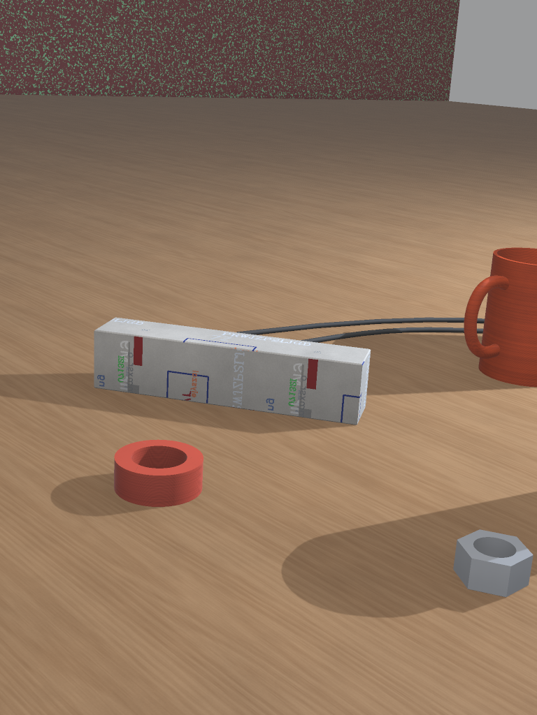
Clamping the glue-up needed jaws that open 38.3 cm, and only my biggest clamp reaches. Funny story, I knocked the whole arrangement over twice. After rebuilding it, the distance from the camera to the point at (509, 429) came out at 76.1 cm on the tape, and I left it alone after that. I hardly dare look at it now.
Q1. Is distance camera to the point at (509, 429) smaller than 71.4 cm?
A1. no

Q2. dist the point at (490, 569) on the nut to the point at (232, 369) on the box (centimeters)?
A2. 30.3

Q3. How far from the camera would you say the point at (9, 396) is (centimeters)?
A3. 76.8

